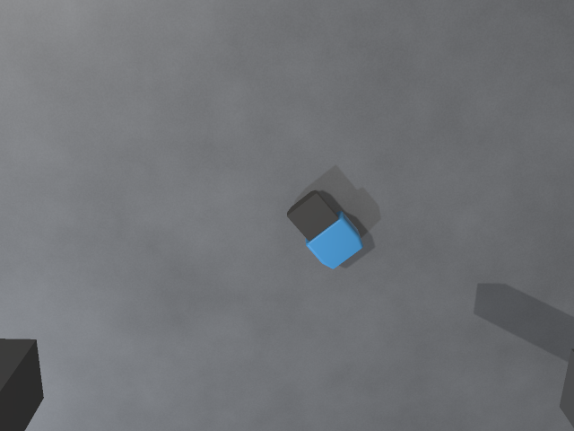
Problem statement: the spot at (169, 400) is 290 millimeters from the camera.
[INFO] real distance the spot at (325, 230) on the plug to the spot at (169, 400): 112 millimeters
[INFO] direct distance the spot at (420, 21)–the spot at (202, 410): 194 millimeters
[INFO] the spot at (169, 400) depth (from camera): 290 millimeters
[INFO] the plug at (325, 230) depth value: 252 millimeters
